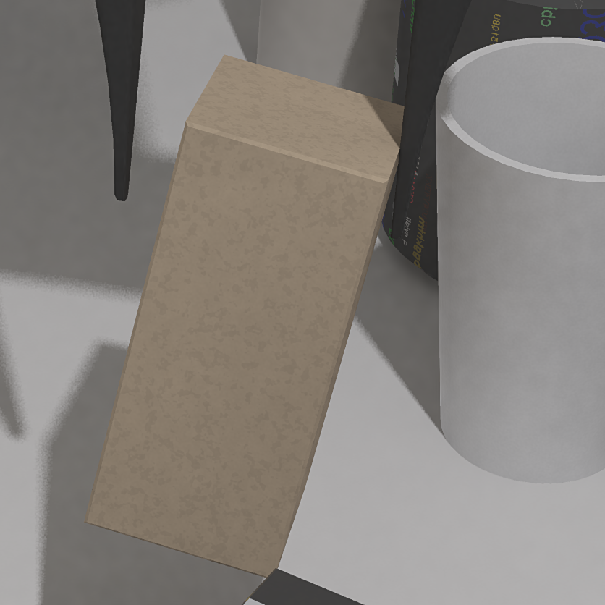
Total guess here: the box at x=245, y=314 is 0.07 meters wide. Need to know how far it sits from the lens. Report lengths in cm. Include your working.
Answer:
Physical size ≈ 4.8 cm
Endpoints: (143, 286), (345, 345)
Size in pixels = √((345 - 143)² + (345 - 286)²) = 210 px
Focal length ≈ 2990 px
Depth = focal length × physical size / size in pixels = 2990 × 4.8 / 210 = 68.3 cm
